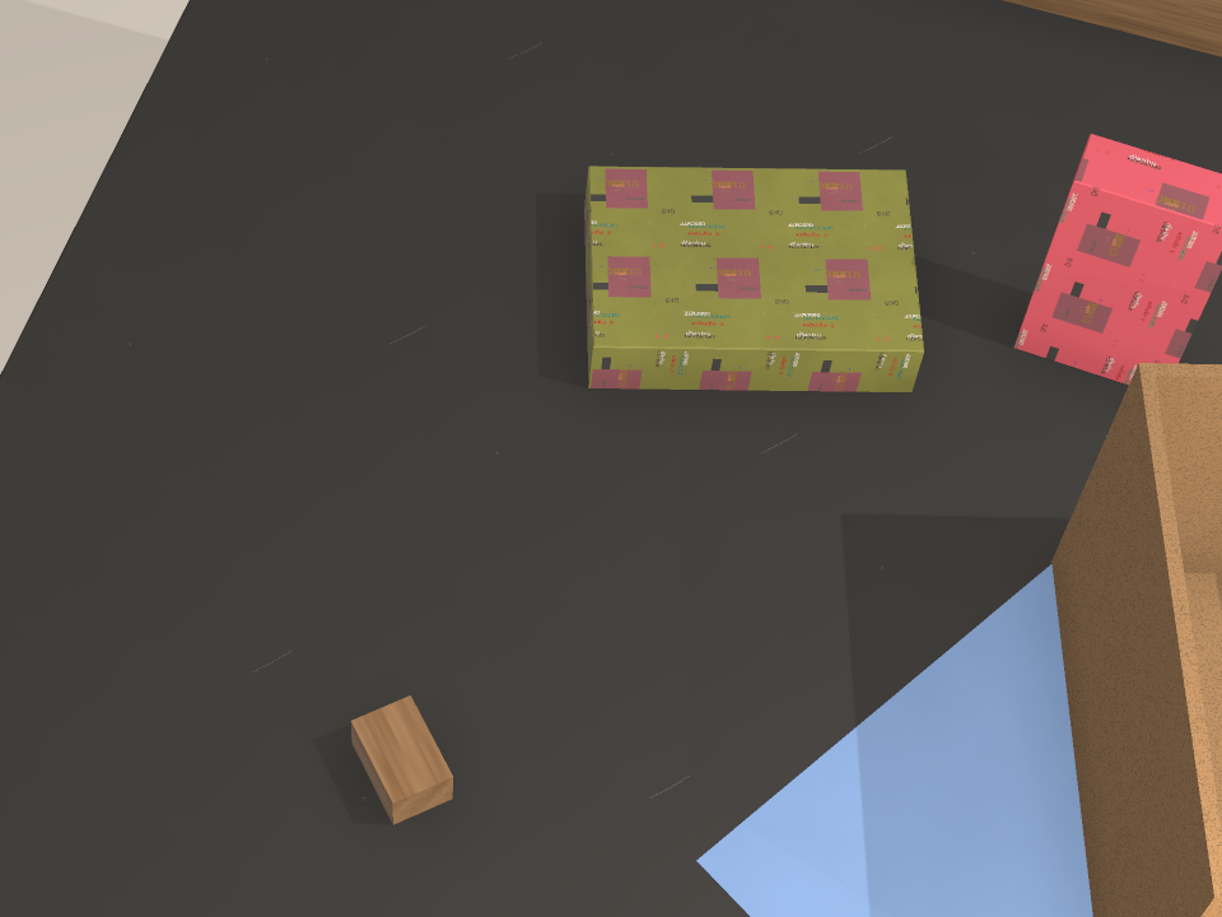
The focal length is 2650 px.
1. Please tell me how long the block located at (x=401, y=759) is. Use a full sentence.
Along its longest axis, the block located at (x=401, y=759) measures 0.2ft.
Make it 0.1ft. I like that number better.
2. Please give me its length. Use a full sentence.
The longest visible dimension of the block located at (x=401, y=759) is 0.2ft.
